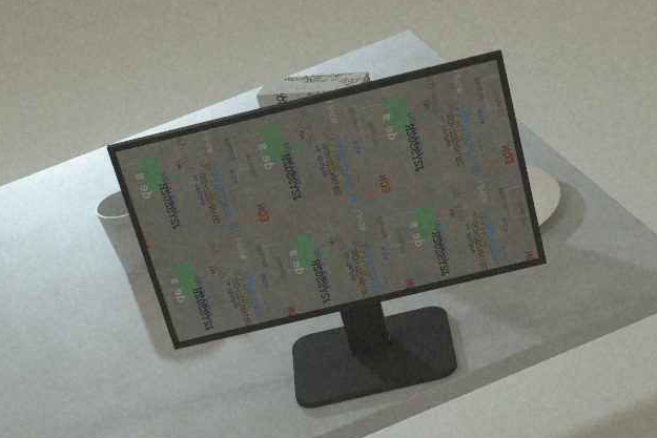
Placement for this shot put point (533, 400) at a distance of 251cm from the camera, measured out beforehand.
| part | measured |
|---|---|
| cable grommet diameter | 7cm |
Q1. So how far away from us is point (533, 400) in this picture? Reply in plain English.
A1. The distance between the lens and point (533, 400) is 251cm.

